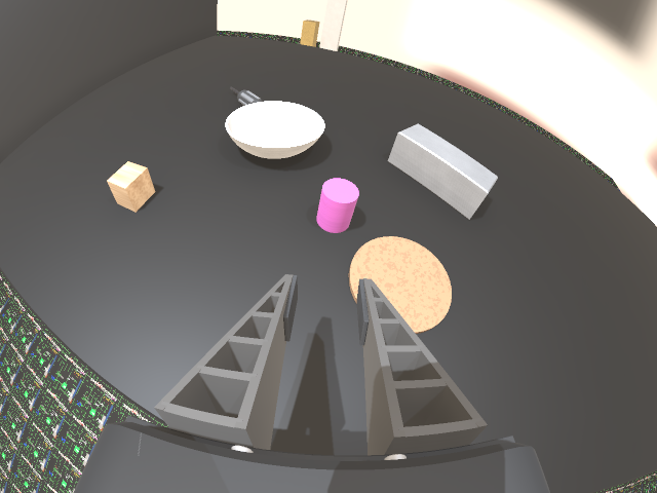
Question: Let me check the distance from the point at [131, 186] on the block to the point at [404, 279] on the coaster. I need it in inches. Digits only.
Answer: 9.8

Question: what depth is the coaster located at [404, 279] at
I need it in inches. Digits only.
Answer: 8.6

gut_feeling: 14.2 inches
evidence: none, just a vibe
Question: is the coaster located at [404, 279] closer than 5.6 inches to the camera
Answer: no

